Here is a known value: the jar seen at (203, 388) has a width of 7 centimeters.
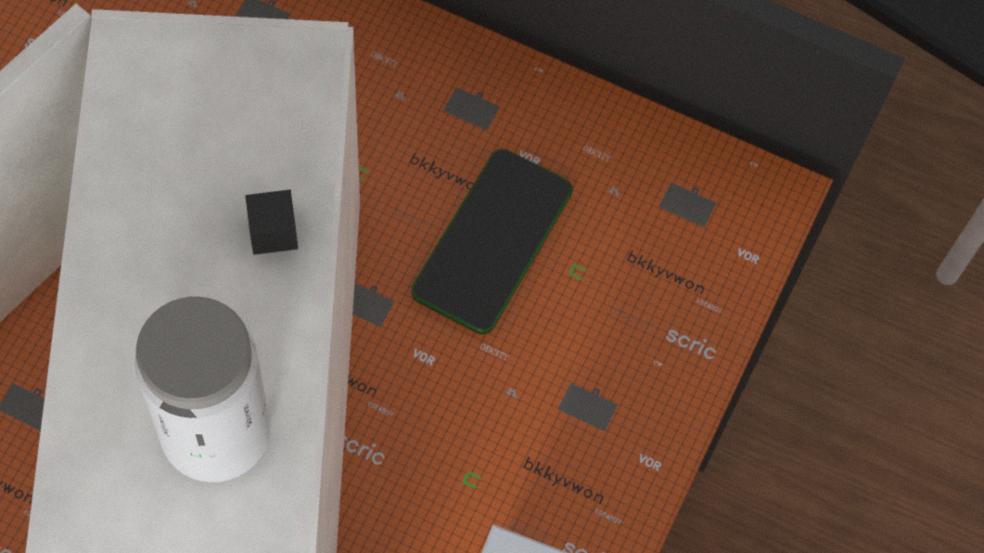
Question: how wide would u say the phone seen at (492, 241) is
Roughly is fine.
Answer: 8 centimeters

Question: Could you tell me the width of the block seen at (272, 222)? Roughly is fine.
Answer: 3 centimeters

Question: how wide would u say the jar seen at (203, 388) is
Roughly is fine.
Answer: 7 centimeters

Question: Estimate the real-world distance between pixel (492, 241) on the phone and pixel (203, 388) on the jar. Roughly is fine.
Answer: 56 centimeters

